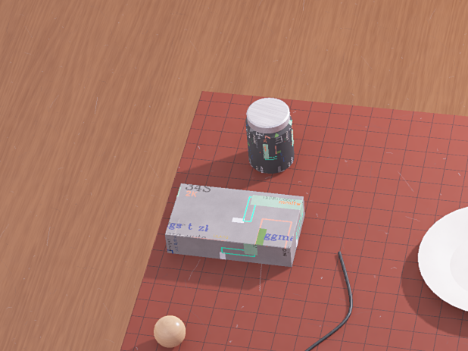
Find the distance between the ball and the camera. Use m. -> about 2.67 m
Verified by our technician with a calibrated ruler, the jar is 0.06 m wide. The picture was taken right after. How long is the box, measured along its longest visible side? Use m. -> about 0.17 m
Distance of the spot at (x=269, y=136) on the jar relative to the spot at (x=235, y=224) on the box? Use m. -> about 0.13 m
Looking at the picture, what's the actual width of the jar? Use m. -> 0.06 m
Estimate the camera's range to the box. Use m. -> about 2.58 m
